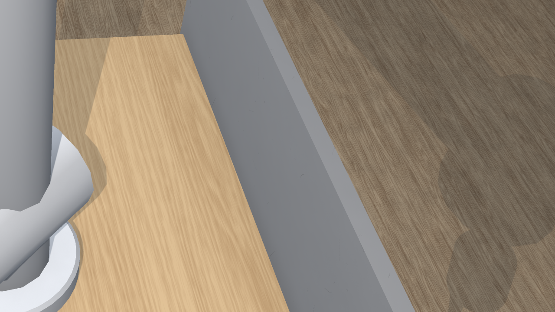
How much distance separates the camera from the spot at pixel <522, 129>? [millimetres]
2078 millimeters

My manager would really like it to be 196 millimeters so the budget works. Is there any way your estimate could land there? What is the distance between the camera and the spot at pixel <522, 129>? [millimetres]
2078 millimeters

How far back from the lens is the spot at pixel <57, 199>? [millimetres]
599 millimeters

